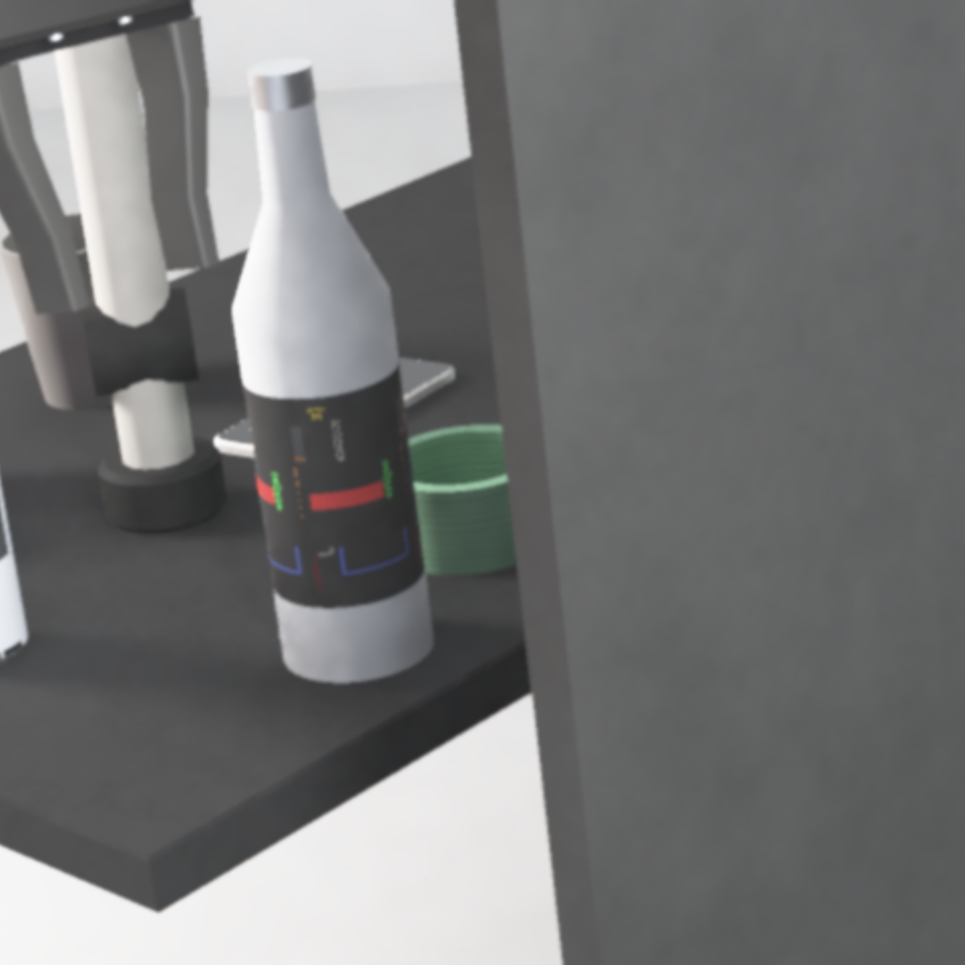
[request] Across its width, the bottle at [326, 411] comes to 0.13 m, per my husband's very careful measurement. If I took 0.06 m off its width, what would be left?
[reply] 0.07 m.
